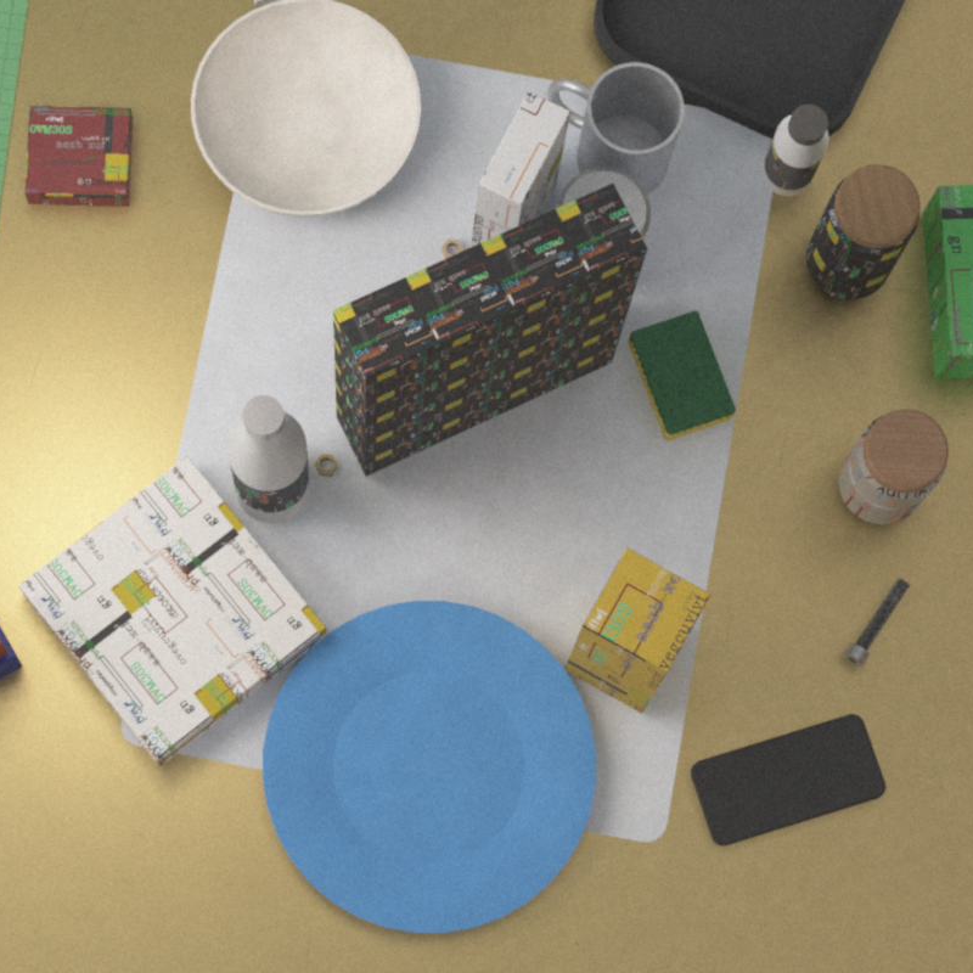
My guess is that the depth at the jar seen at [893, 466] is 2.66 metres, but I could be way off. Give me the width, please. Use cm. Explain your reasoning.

Depth ≈ 221.8 cm
Edges: (860, 438), (927, 495)
Size in the image = sqrt((927 - 860)^2 + (495 - 438)^2) = 88 px
Focal length ≈ 2890 px
Actual size = depth * size in the image / focal length = 221.8 * 88 / 2890 = 6.8 cm
